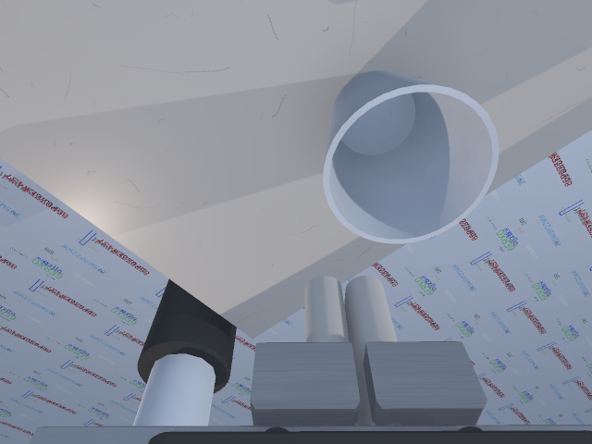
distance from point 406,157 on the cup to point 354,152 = 36 mm.
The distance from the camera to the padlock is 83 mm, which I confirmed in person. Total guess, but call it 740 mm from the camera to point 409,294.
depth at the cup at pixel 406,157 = 254 mm.
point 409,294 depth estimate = 1551 mm.
